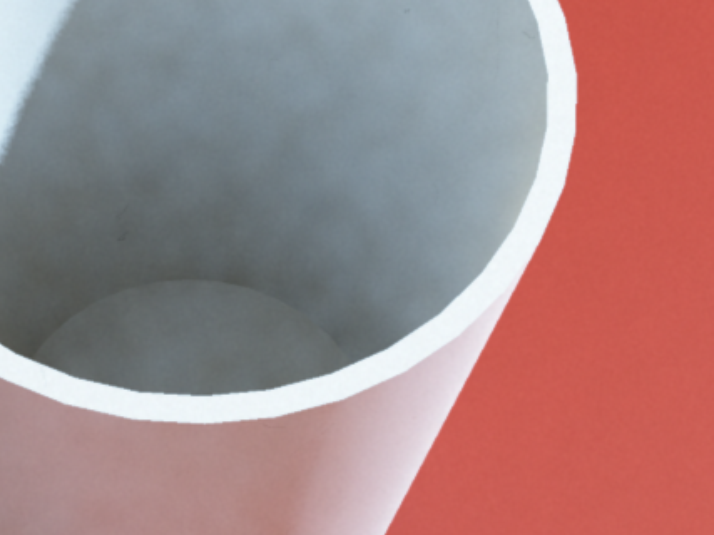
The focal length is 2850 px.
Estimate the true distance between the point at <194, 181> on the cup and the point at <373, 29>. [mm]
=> About 47 millimetres
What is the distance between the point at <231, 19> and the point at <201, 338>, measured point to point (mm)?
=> About 59 millimetres
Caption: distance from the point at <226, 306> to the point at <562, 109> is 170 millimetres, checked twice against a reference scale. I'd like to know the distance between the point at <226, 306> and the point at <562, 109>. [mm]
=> 170 millimetres
